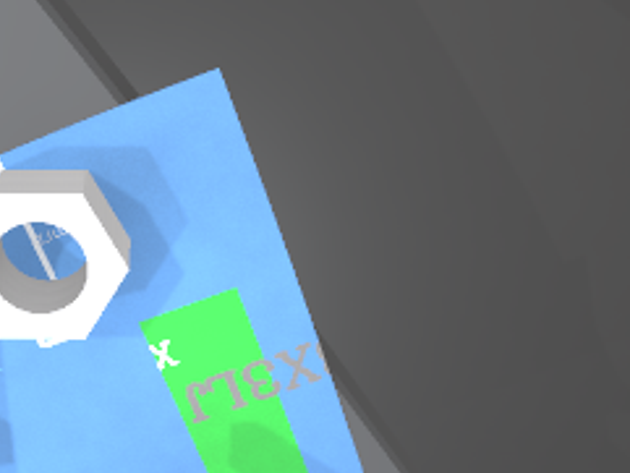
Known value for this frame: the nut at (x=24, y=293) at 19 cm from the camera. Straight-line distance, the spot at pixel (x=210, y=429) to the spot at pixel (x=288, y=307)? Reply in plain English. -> It comes to 4.1 cm.
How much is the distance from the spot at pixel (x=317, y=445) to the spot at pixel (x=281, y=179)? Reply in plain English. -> I get 83.9 cm.
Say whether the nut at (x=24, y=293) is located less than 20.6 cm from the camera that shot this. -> Yes
